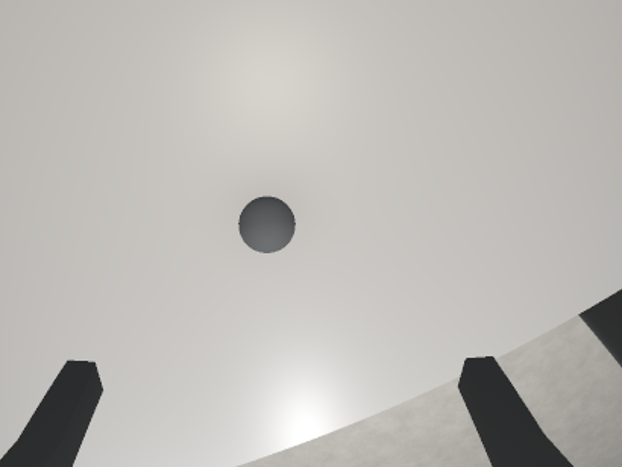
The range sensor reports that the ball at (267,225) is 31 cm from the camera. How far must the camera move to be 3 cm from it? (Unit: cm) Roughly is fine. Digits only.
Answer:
28
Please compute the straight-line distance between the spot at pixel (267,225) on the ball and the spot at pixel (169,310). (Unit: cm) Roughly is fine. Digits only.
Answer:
13
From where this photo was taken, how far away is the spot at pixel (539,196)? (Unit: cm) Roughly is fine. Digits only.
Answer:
36
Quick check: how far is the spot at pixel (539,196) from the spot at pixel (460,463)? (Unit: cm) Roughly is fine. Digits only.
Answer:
141
